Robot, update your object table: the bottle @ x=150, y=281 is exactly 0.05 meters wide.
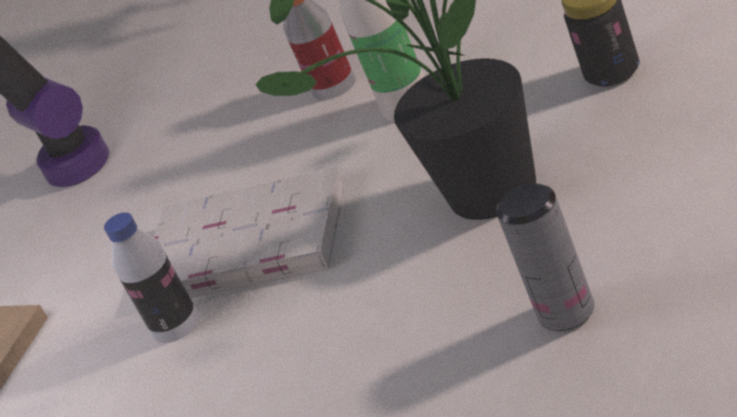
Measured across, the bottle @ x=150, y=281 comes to 0.05 meters.
